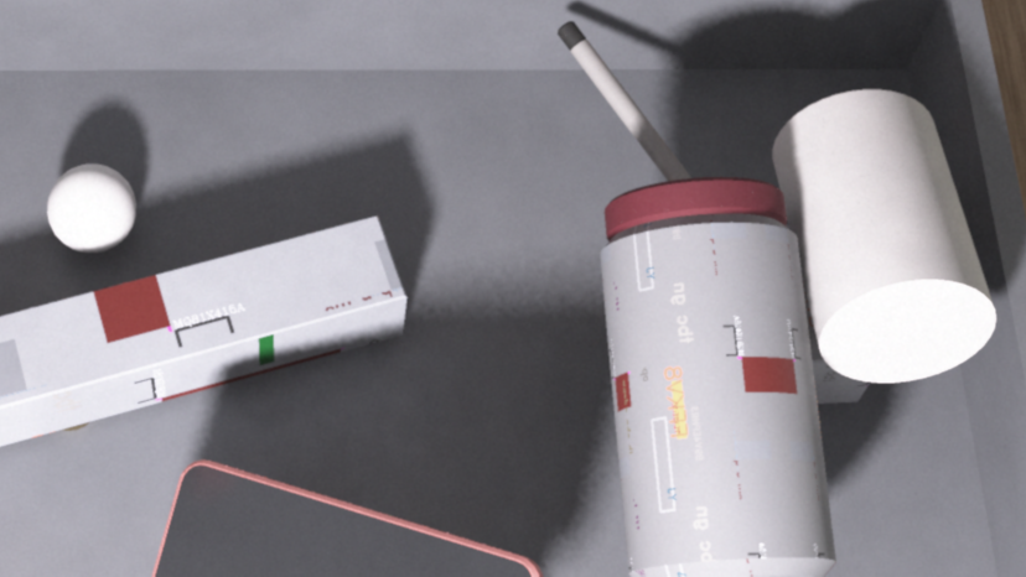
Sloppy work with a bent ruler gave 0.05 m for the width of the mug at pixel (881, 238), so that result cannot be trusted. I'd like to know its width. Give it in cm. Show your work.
Distance ≈ 81.8 cm
Edges: (799, 256), (962, 215)
Apparent span = sqrt((962 - 799)^2 + (256 - 215)^2) = 168 px
Focal length ≈ 2050 px
True span = distance * apparent span / focal length = 81.8 * 168 / 2050 = 6.7 cm
